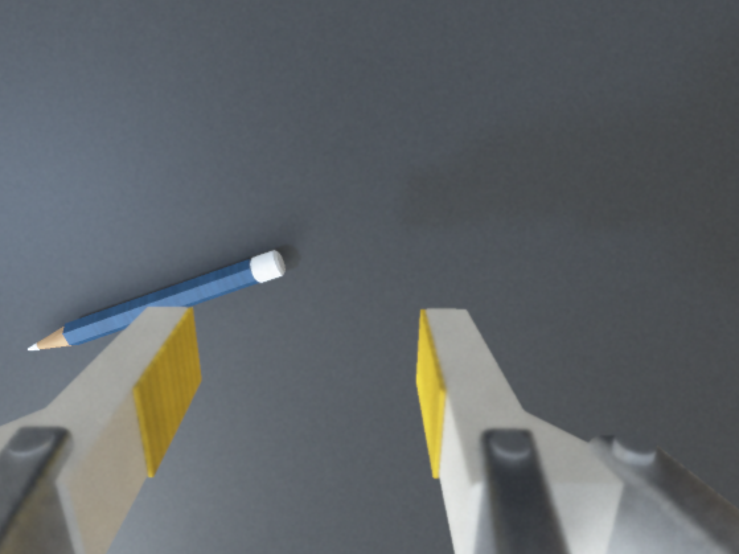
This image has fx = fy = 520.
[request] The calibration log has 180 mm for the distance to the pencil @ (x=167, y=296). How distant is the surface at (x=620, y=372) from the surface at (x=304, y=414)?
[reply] approximately 124 mm
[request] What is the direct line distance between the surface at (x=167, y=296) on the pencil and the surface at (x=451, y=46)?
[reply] approximately 124 mm
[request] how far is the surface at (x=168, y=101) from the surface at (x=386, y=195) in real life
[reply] approximately 76 mm
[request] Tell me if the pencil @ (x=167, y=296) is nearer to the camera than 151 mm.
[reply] no
